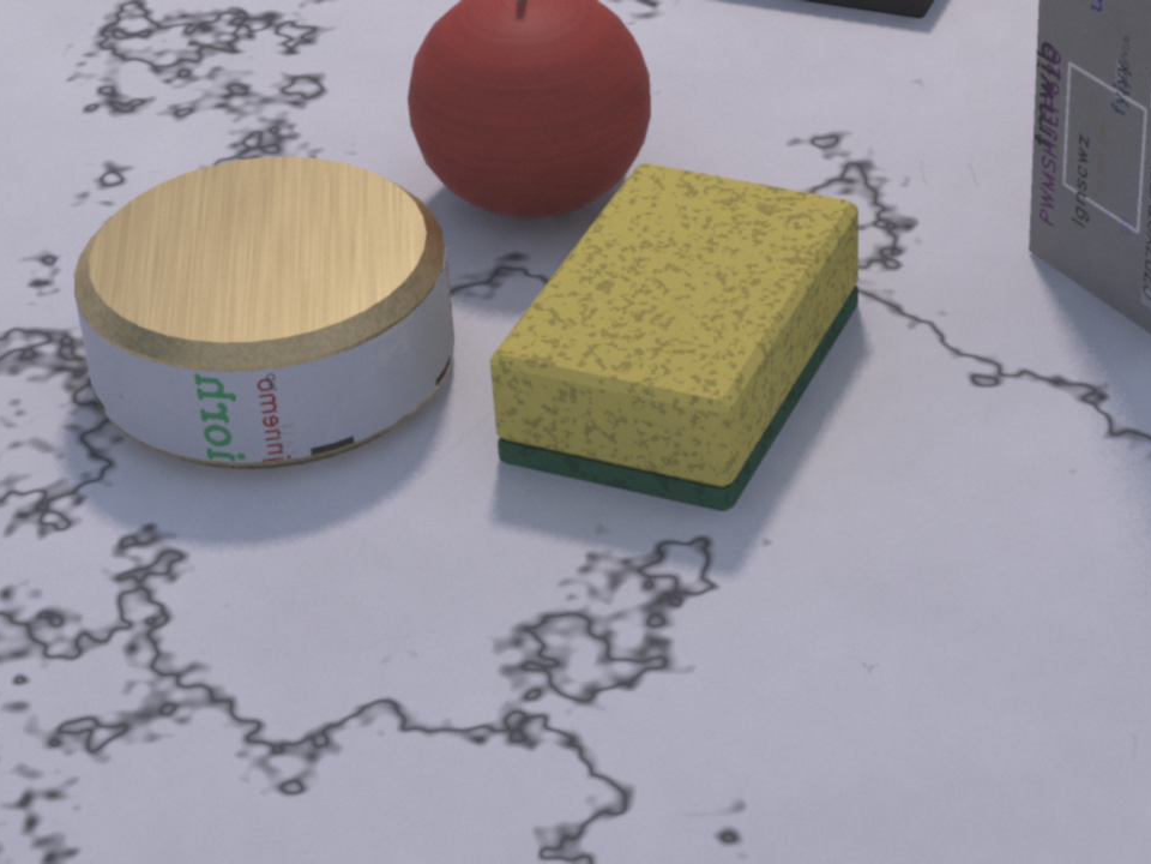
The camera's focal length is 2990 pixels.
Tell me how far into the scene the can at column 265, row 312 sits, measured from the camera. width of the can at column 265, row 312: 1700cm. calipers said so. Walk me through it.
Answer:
1700cm can't be right, so I'll go by the picture.
Physical size: about 8.2 cm
Endpoints: (83, 335), (448, 290)
Size in the image = sqrt((448 - 83)^2 + (335 - 290)^2) = 368 px
Depth = focal length * physical size / size in the image = 2990 * 8.2 / 368 = 66.6 cm
